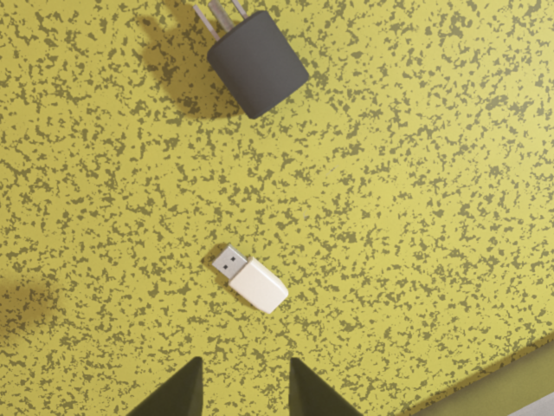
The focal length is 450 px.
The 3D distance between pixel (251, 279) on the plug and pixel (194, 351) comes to 52 mm.
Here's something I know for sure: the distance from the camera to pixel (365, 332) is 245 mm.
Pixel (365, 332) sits 245 mm from the camera.
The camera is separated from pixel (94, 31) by 198 mm.
